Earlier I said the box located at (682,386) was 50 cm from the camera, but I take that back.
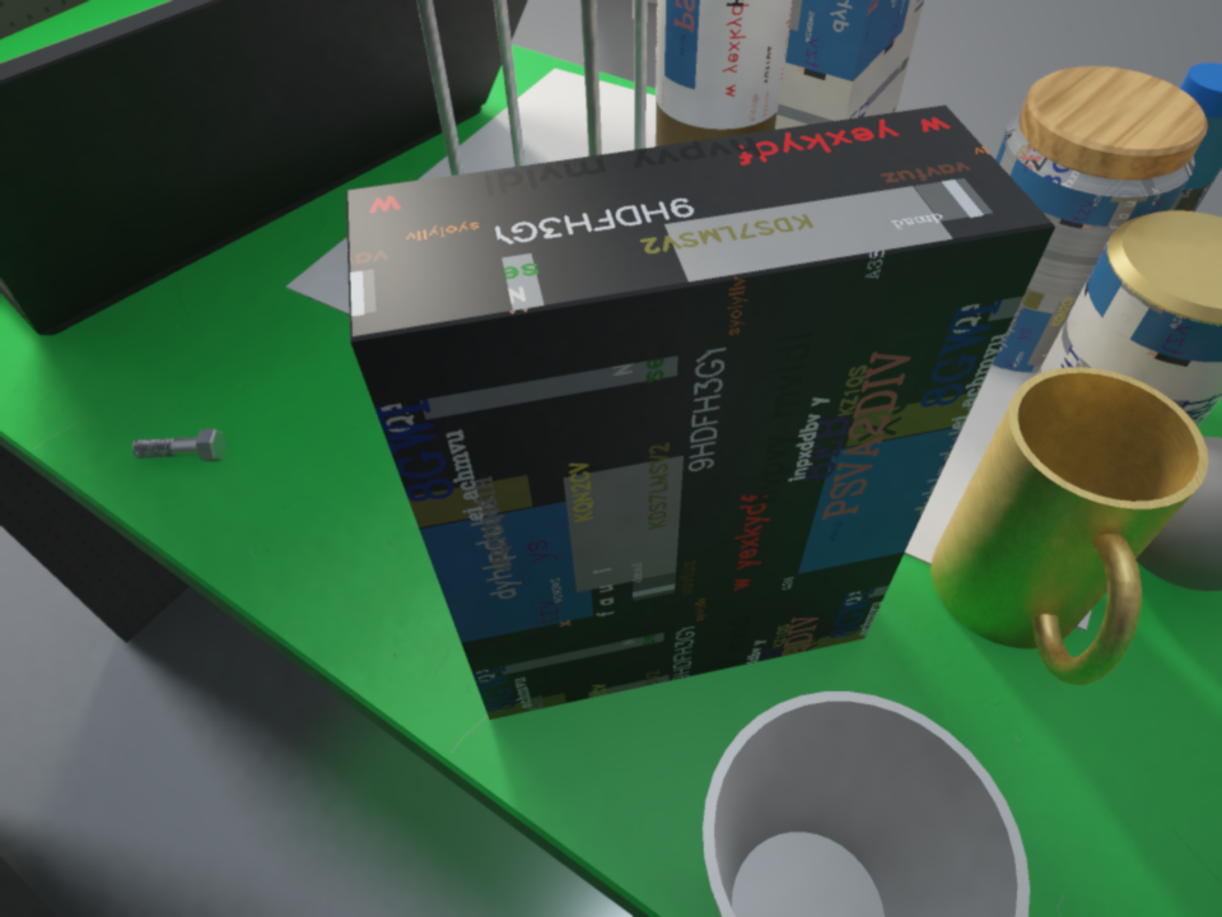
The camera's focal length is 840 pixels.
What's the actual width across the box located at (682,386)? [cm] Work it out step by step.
Distance from the camera ≈ 22.6 cm
Endpoints: (394, 458), (987, 373)
Apparent size = √((987 - 394)² + (458 - 373)²) = 599 px
Physical size = distance from the camera · apparent size / focal length = 22.6 · 599 / 840 = 16.1 cm
